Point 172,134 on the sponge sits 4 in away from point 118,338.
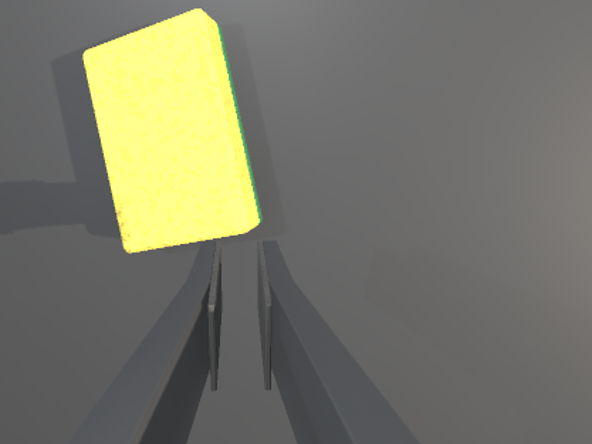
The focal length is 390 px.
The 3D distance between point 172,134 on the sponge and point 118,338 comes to 4 in.
